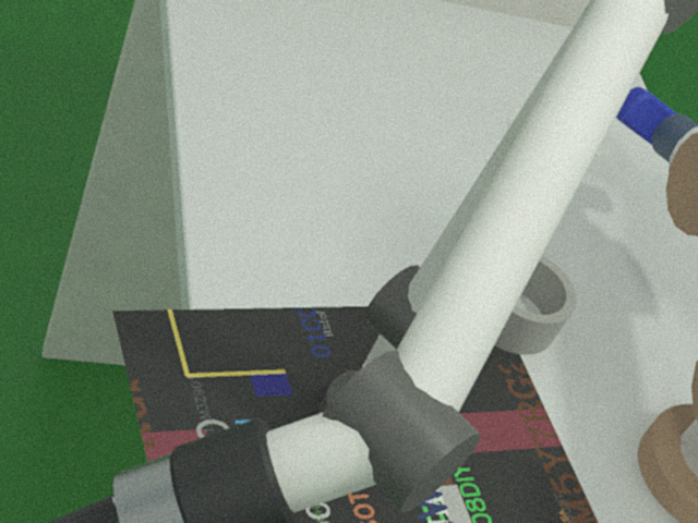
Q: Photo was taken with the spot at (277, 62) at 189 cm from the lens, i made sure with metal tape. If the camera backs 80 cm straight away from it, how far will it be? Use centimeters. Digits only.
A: 269
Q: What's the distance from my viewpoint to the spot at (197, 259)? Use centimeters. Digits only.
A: 156.9
